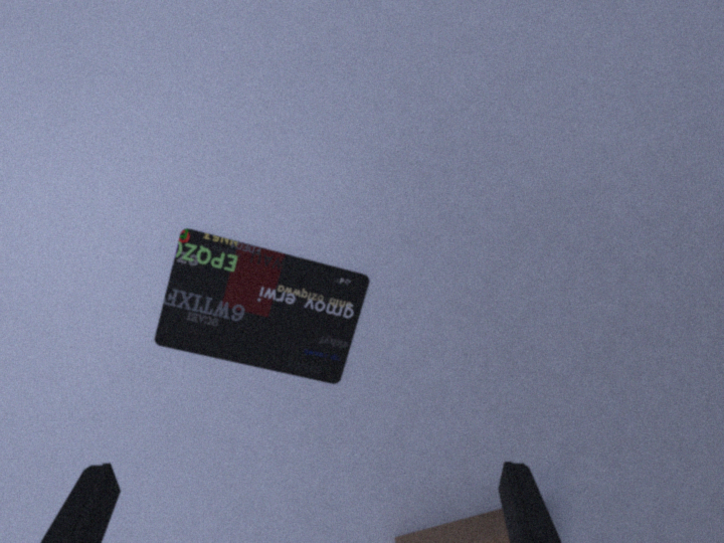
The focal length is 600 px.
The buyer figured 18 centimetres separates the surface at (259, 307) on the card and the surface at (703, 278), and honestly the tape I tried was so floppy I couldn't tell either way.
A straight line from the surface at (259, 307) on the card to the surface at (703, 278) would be 22 centimetres long.
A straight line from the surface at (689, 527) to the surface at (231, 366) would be 26 centimetres long.
